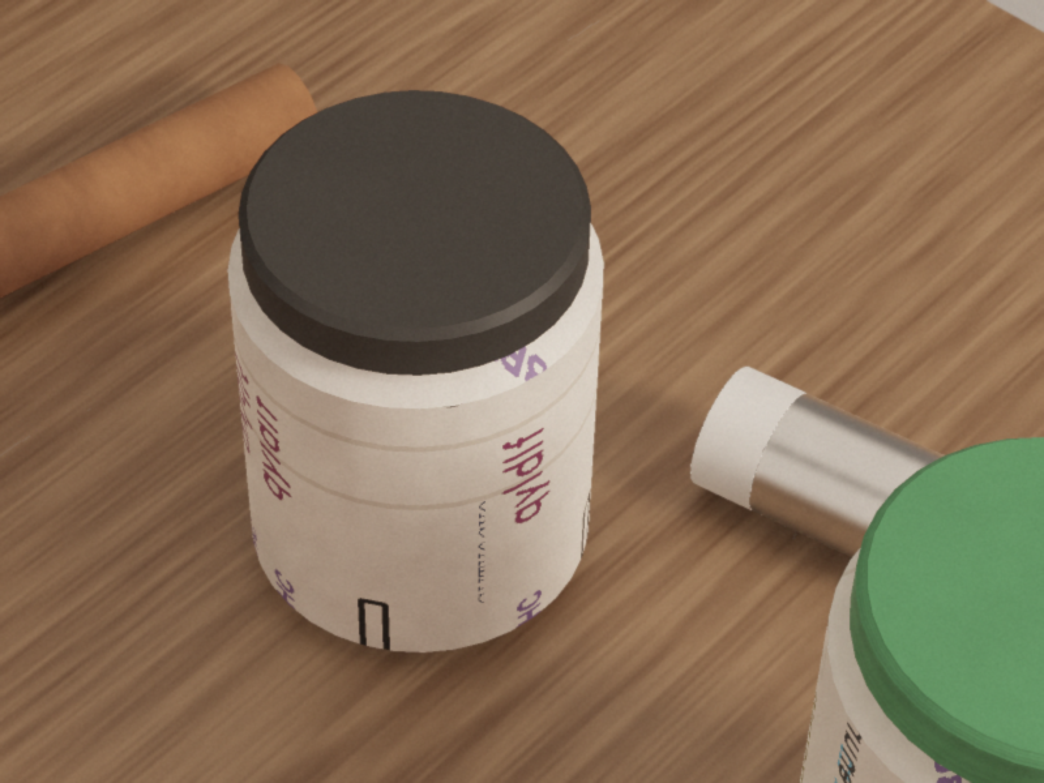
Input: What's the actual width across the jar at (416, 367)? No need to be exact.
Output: 8 cm.
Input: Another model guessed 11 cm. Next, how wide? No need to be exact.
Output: 8 cm.
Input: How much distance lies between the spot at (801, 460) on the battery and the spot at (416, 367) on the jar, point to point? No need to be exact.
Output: 13 cm.
